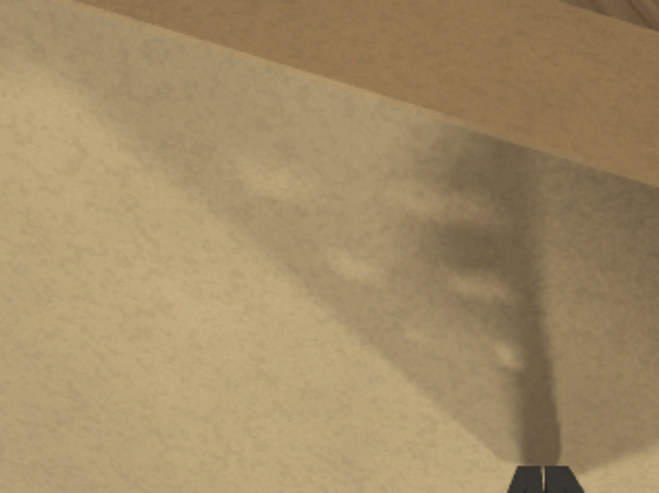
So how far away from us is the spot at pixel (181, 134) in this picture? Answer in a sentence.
The depth is 156 millimetres.
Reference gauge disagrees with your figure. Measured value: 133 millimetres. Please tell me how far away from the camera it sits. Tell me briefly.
Depth: 133 millimetres.
